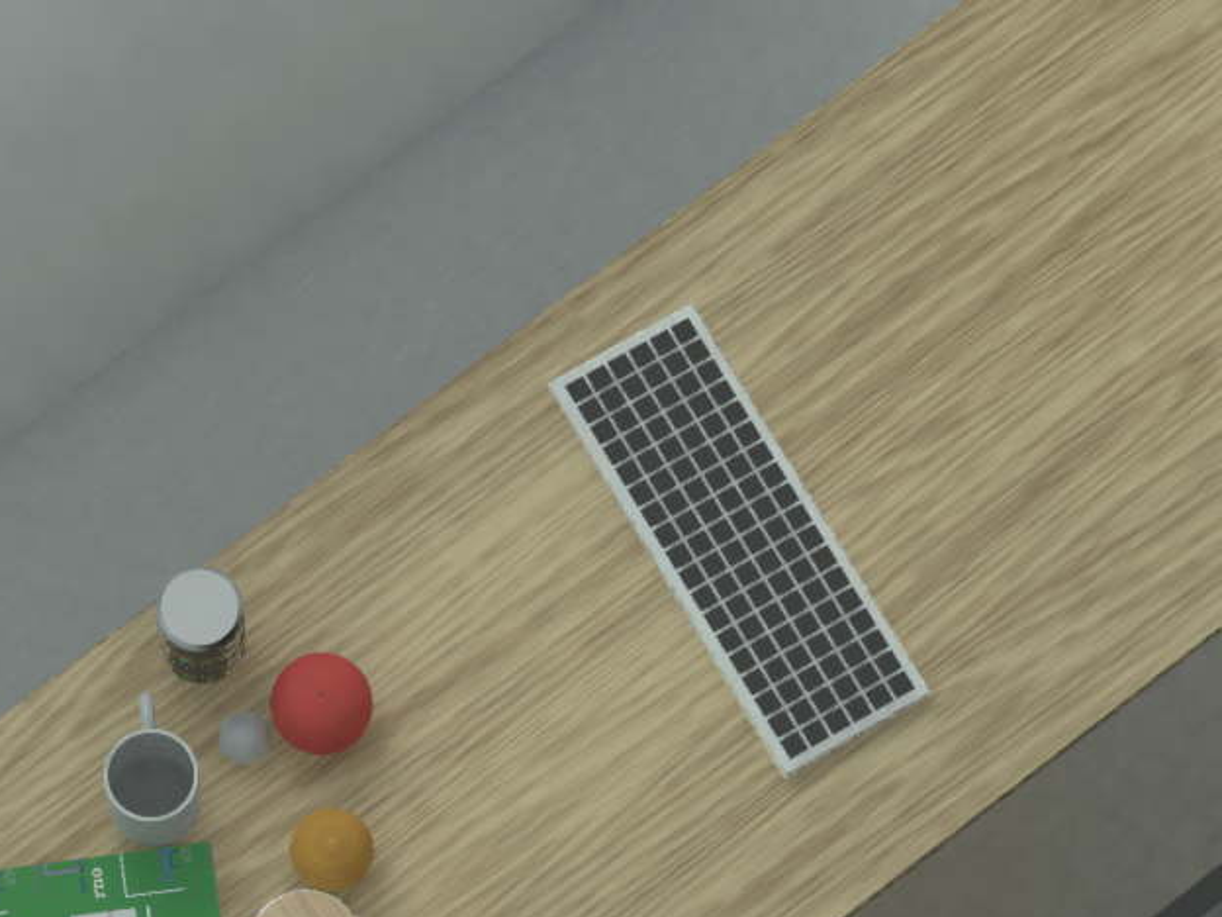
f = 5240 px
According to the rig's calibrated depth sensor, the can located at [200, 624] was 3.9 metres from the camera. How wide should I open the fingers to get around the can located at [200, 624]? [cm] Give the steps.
Distance ≈ 390.0 cm (your figure)
Edge pixels: (157, 625), (243, 625)
Apparent size = 243 - 157 = 86 px
Actual size = distance * apparent size / focal length = 390.0 * 86 / 5240 = 6.4 cm
